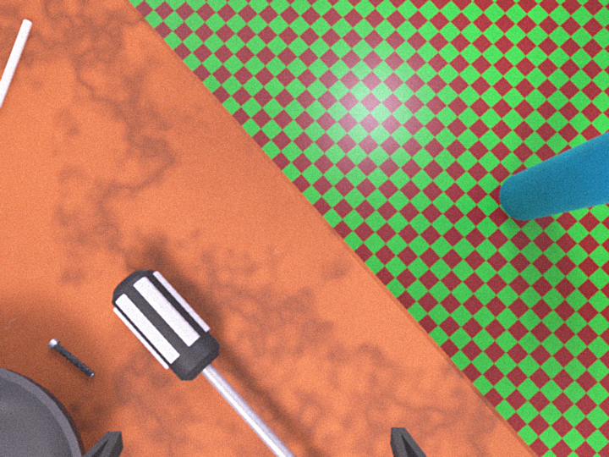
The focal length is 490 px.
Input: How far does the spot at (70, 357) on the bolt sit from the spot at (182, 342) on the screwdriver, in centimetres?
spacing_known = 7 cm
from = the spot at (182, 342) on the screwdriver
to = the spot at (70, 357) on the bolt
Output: 7 cm.
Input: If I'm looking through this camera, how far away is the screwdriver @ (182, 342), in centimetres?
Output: About 23 cm.
